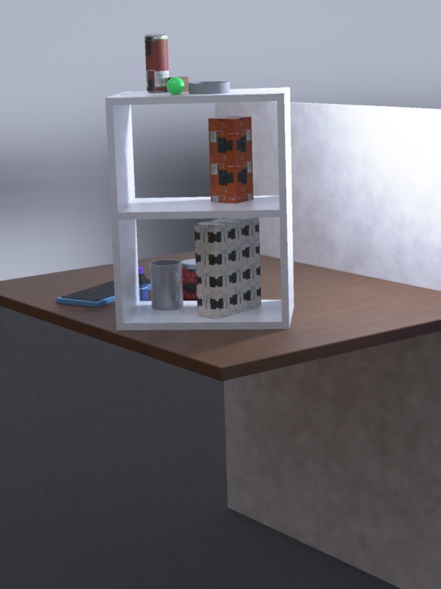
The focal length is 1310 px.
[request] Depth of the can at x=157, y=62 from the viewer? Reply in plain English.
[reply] Looks like 3.05 m.
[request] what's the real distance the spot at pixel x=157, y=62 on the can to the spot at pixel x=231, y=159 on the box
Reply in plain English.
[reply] That's roughly 0.28 m.
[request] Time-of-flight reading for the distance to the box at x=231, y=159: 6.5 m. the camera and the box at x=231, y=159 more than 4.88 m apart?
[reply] Yes
